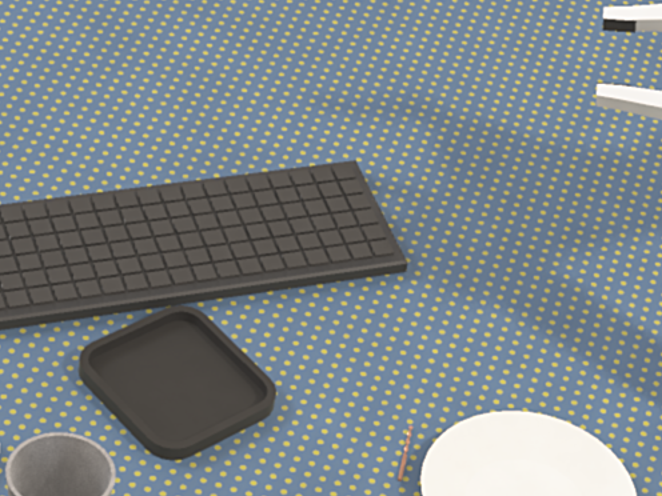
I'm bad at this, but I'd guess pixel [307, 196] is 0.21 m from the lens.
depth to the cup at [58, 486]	1.77 m
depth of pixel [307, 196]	2.07 m
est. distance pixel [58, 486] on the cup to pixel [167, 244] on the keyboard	0.29 m
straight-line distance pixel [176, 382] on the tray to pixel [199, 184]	0.22 m
